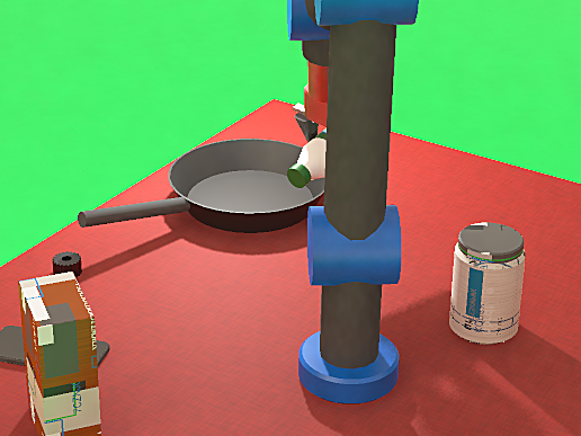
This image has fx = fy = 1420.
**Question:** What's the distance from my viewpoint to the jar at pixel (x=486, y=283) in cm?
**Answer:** 173 centimeters

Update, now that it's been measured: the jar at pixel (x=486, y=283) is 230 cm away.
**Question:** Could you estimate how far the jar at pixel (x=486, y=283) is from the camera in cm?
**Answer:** 230 centimeters

